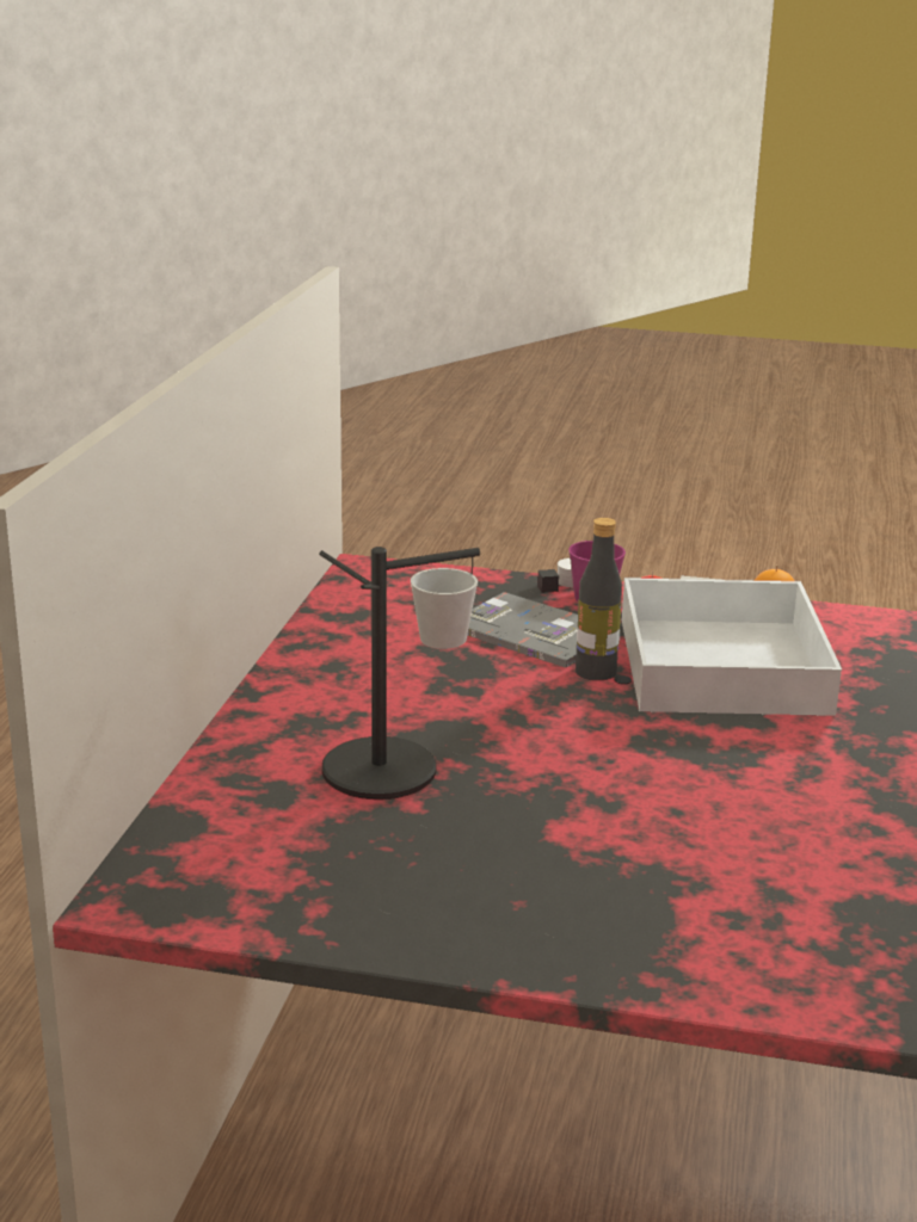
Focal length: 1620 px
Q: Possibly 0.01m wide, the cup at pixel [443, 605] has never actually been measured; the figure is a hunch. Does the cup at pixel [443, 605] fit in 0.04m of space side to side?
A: no
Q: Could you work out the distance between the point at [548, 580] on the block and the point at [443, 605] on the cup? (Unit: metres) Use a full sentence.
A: In the real scene, the point at [548, 580] on the block and the point at [443, 605] on the cup are separated by 0.66m, point to point.
